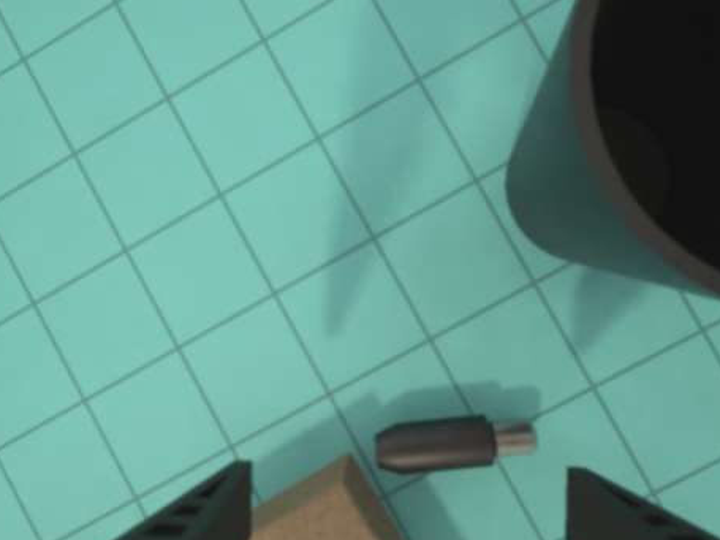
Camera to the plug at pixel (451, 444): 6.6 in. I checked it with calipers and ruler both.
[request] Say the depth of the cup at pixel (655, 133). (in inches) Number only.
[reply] 6.9
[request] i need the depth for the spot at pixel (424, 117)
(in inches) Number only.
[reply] 7.4
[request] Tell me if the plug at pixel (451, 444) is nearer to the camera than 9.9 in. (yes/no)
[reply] yes
